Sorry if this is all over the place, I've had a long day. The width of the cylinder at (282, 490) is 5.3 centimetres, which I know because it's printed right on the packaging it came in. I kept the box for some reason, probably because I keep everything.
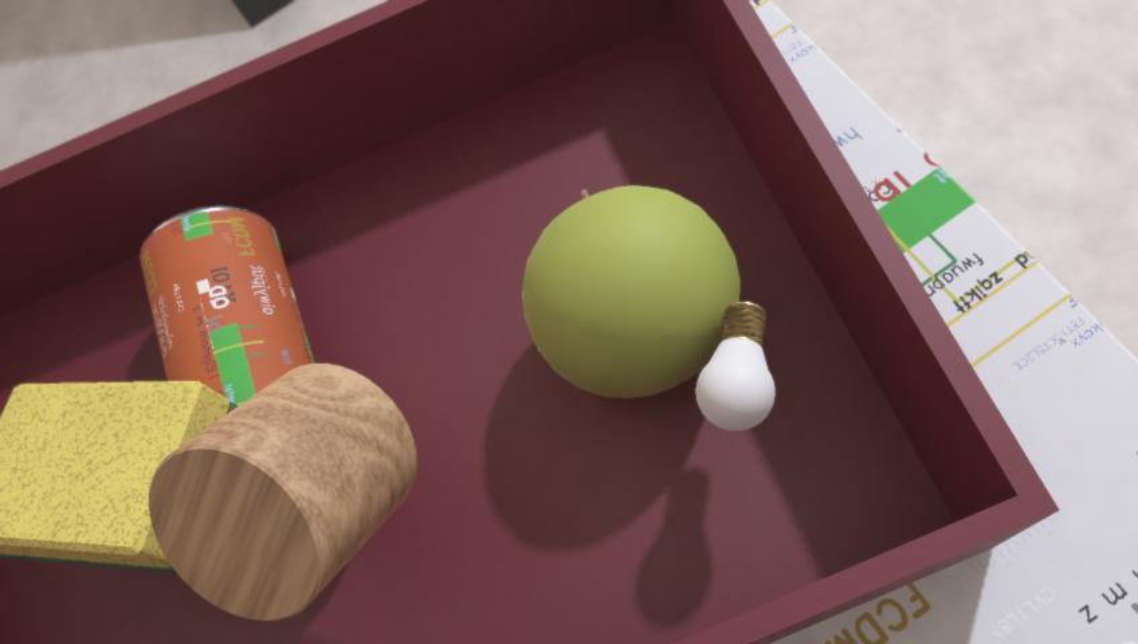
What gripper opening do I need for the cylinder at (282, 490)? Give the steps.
Actual size ~ 5.3 cm (from the question)
There's nothing to calculate: the width is 5.3 cm.
